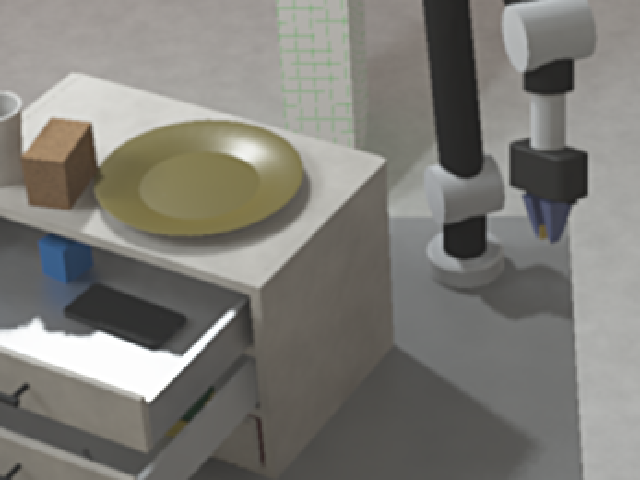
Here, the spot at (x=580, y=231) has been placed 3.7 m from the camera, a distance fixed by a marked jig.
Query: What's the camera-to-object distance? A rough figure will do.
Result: 3.7 m
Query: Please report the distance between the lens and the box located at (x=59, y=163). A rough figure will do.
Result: 2.1 m
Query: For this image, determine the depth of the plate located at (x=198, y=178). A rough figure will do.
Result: 2.2 m
